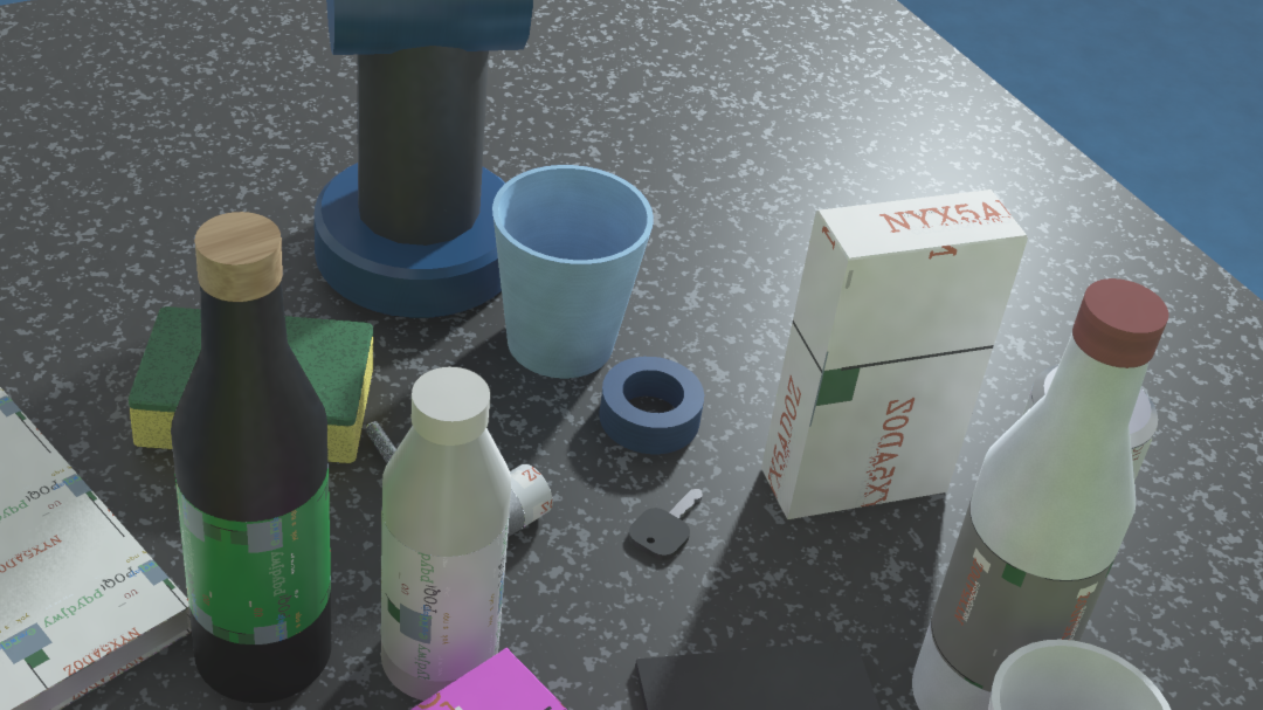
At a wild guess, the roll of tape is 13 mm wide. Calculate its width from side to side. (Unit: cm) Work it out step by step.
Depth ≈ 84.2 cm
Endpoints: (602, 399), (700, 411)
Span in the image = √((700 − 602)² + (411 − 399)²) = 99 px
Focal length ≈ 1650 px
True span = depth × span in the image ÷ focal length = 84.2 × 99 ÷ 1650 = 5.1 cm
